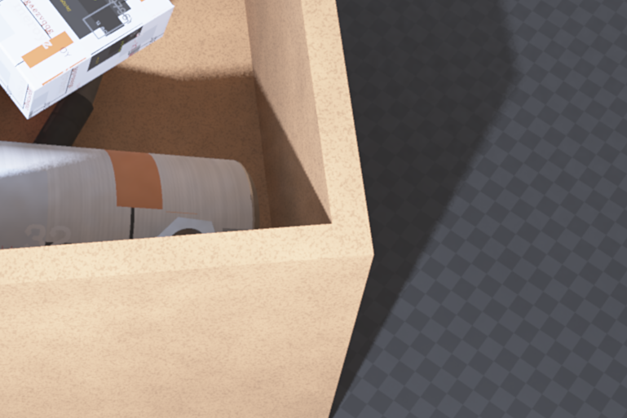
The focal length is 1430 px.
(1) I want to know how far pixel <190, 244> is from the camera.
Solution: 0.494 metres
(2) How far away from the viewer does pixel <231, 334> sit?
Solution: 0.552 metres
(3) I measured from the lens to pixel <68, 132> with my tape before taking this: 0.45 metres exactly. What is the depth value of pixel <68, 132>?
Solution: 0.45 metres
